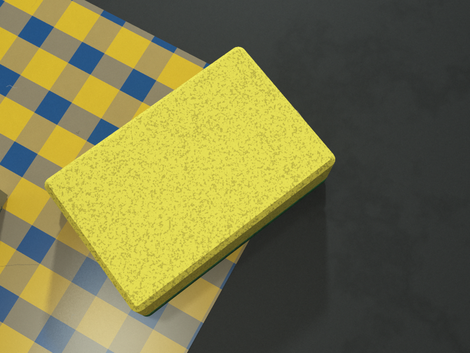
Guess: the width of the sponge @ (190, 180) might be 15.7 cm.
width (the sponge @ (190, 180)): 6.6 cm.
